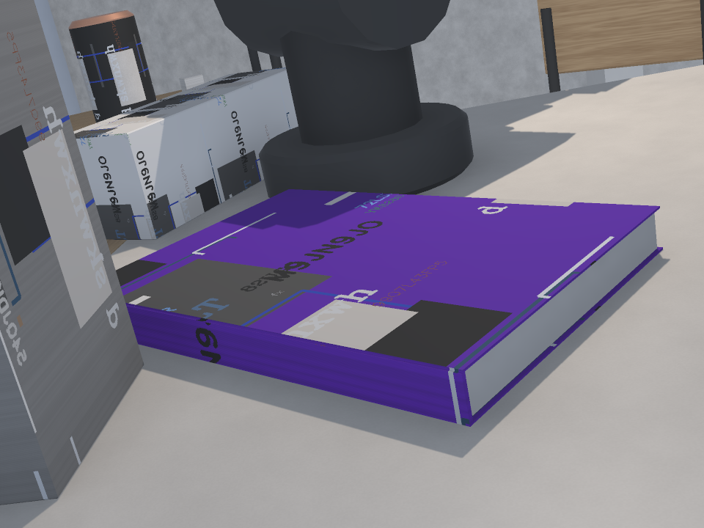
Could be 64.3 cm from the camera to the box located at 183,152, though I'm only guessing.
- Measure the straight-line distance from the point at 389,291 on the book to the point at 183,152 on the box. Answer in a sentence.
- My estimate is 27.3 cm.
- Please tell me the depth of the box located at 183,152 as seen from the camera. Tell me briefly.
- Approximately 58 cm.
